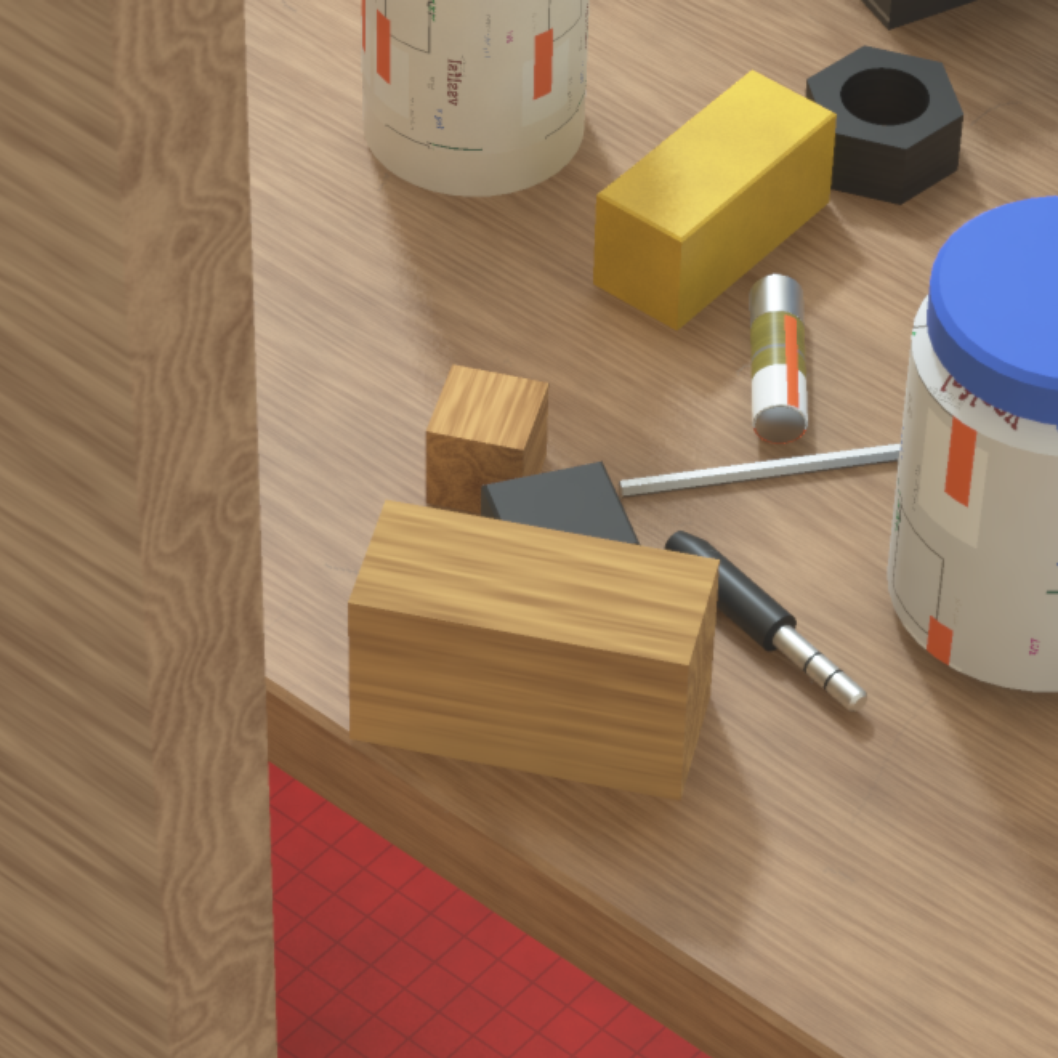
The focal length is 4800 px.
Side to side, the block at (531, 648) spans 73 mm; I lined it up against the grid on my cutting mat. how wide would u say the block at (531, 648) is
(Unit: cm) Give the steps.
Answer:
Real size ~ 7.3 cm (as stated)
There's nothing to calculate: the width is 7.3 cm.
